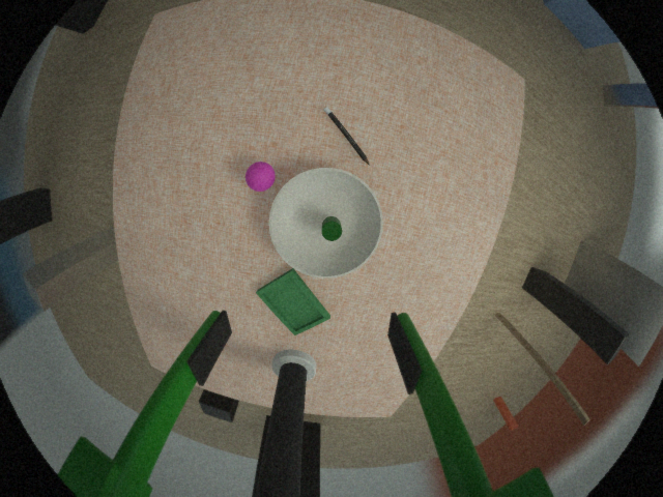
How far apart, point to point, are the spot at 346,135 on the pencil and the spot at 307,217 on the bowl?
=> 126 mm
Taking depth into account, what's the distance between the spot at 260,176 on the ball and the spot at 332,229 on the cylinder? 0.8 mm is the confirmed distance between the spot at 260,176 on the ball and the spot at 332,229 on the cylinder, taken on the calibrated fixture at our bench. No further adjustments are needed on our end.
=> That 0.8 mm doesn't fit this picture. I'd estimate 111 mm.
